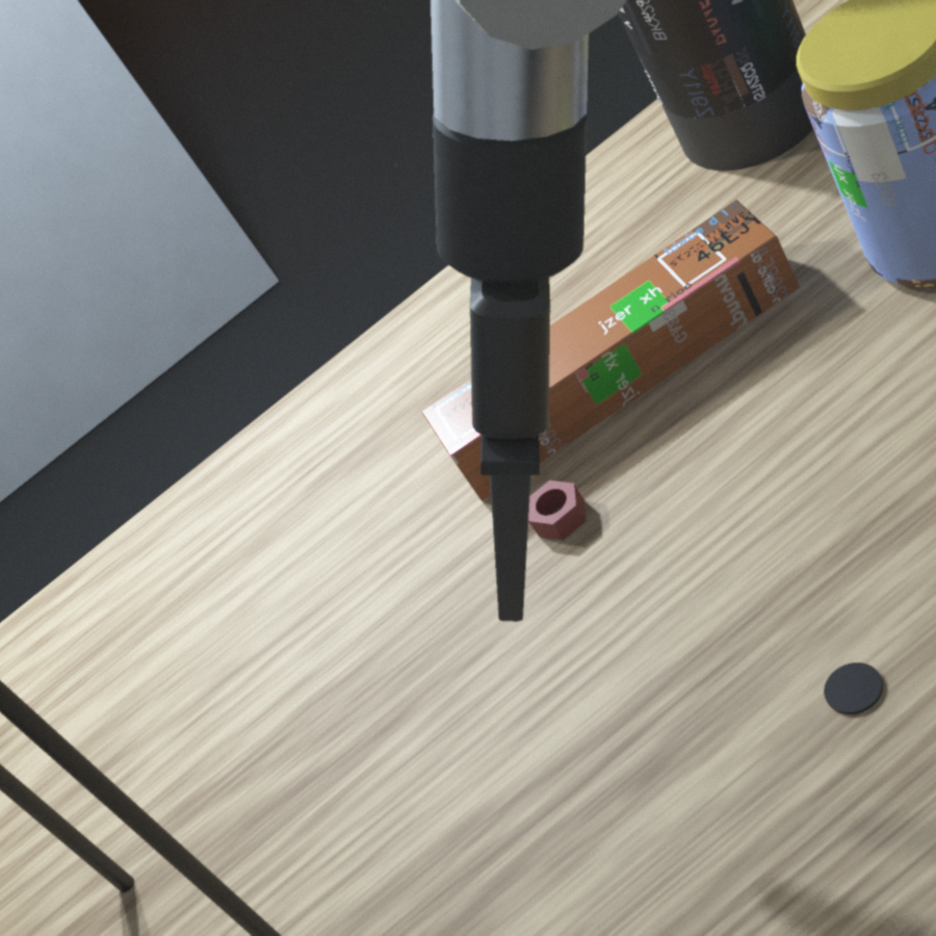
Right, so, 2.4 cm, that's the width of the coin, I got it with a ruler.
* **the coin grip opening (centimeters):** 2.4
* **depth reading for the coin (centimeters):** 73.8
